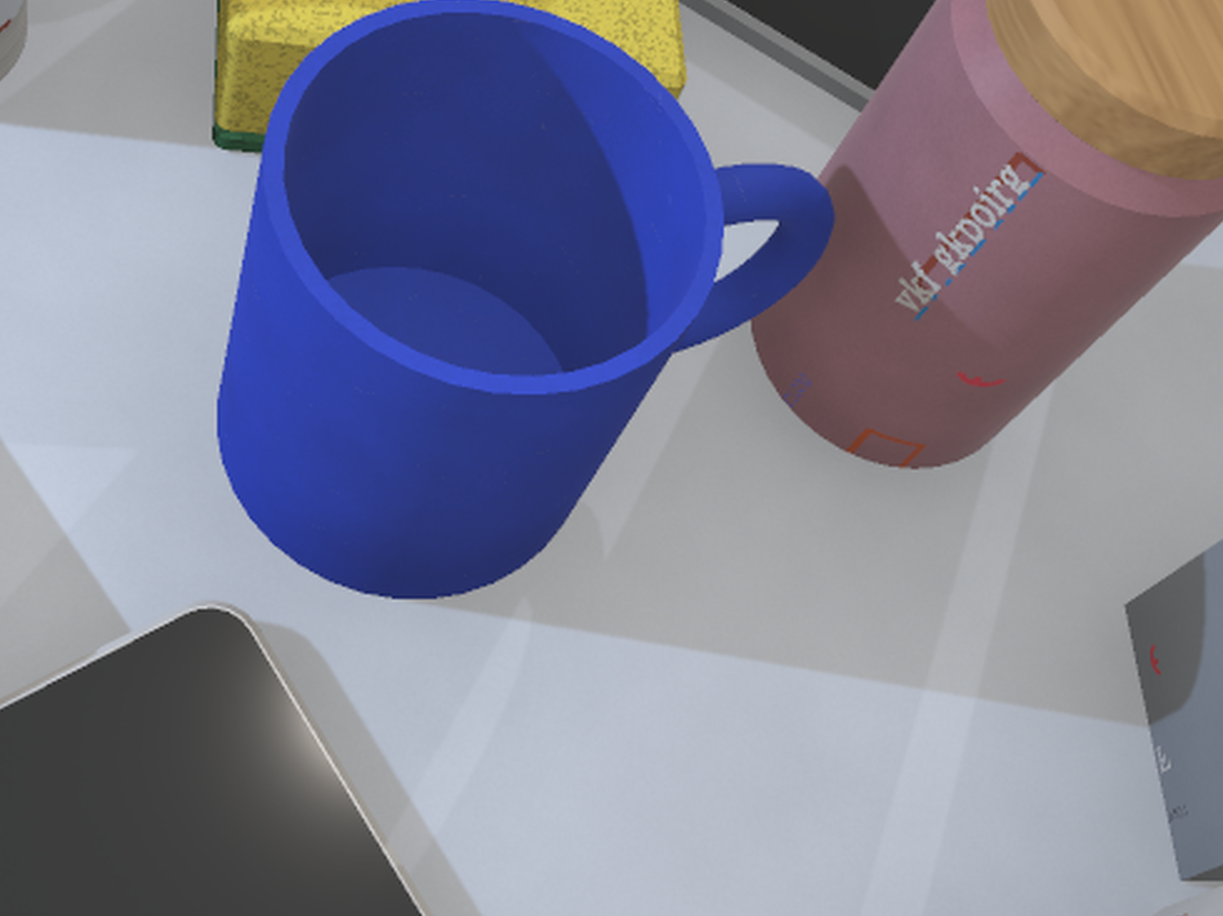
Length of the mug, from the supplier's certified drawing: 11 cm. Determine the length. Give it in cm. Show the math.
Actual span ≈ 11.0 cm (your figure)
Answer: 11.0 cm
